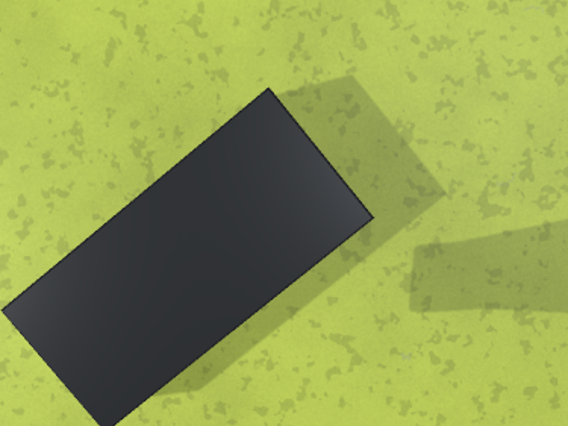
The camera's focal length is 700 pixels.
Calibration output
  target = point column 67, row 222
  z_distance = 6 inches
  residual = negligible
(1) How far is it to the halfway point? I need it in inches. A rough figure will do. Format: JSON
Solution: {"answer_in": 3}
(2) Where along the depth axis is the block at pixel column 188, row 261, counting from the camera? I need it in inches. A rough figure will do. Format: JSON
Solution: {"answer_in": 5}
